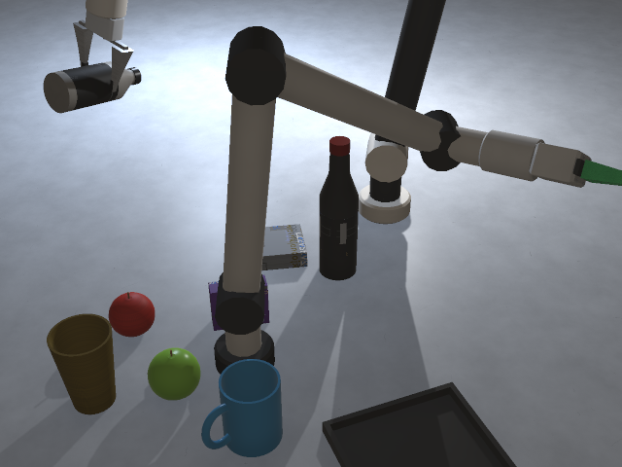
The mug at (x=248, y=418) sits 0.871 m from the camera.
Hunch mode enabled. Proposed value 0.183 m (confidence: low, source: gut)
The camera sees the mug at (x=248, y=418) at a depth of 0.871 m.
